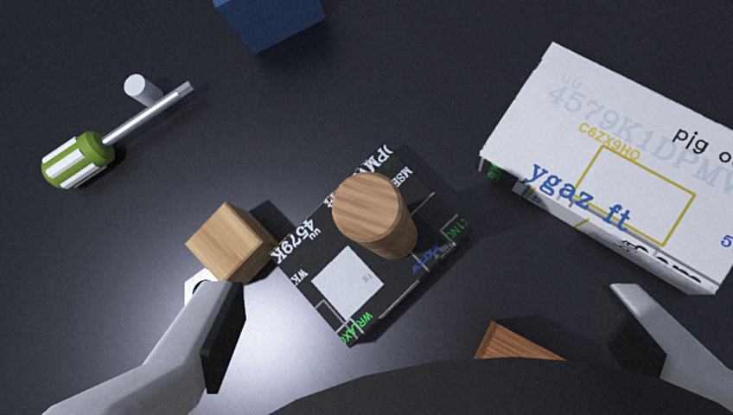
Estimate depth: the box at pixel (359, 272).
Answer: 254 mm
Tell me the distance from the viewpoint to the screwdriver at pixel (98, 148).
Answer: 297 mm
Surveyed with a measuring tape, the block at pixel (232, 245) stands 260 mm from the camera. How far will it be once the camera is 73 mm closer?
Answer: 187 mm
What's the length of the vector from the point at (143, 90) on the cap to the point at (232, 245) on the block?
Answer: 127 mm
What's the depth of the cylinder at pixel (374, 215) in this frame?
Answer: 170 mm
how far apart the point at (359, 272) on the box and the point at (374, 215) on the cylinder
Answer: 95 mm
